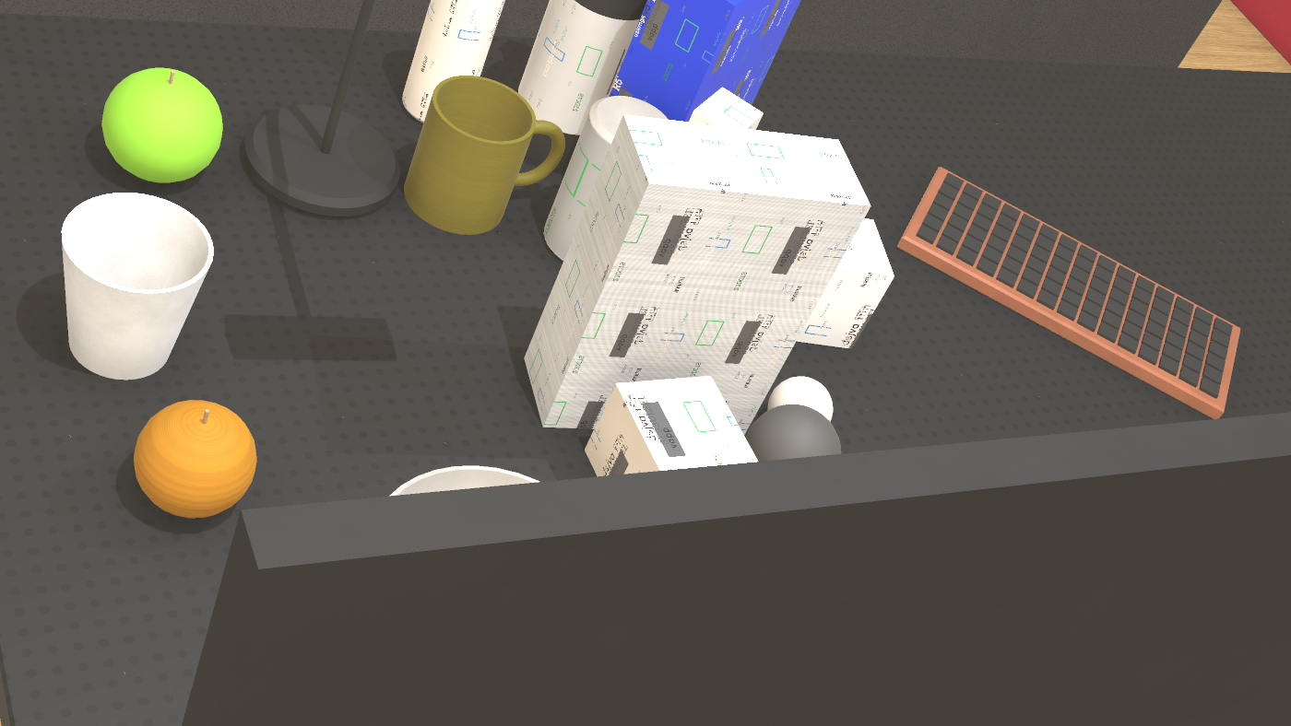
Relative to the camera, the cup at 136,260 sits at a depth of 1.086 m.
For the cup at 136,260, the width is 0.079 m.
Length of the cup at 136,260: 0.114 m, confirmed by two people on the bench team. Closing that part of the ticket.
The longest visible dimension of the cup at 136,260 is 0.114 m.
